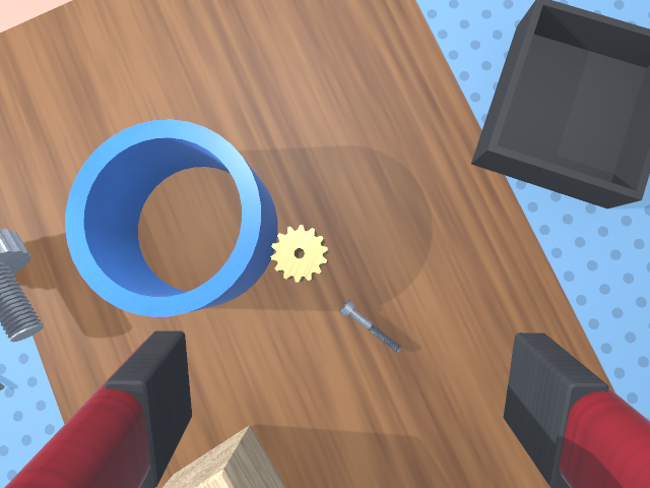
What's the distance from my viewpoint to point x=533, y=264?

Somewhere near 21.5 cm.

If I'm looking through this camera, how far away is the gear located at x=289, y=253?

The depth is 19.9 cm.

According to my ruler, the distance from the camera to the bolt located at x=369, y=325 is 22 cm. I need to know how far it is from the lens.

Depth: 22 cm.

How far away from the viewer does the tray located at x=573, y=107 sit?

23.1 cm from the camera.

